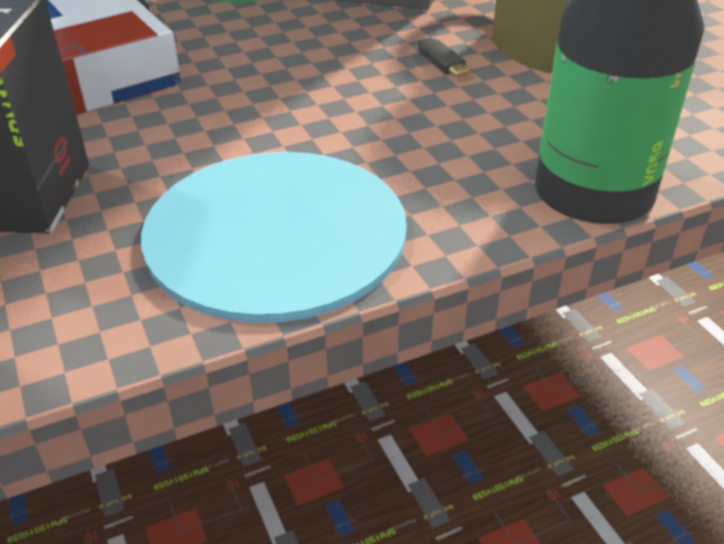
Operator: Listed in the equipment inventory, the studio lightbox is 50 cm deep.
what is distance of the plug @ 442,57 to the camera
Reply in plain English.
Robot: The range from the camera to the plug @ 442,57 is 39.8 cm.
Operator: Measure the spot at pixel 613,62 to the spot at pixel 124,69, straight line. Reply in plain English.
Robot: The straight-line distance between the spot at pixel 613,62 and the spot at pixel 124,69 is 21.8 cm.
